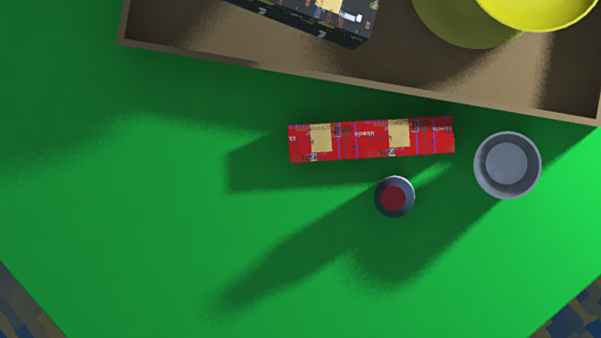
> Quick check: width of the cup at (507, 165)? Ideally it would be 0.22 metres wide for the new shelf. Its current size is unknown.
0.08 metres.
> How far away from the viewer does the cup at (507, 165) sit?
4.12 metres.
